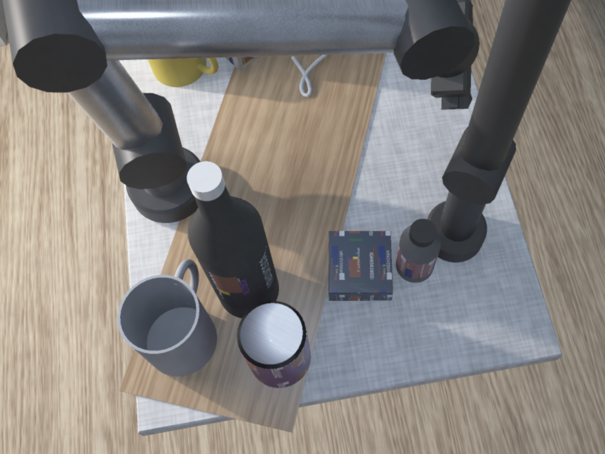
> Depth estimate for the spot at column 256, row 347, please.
~734mm
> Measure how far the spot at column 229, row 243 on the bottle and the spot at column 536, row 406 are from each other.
~1173mm
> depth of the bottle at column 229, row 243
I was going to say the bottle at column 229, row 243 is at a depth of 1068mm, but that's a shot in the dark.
~673mm
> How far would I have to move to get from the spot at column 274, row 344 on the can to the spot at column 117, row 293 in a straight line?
~1119mm
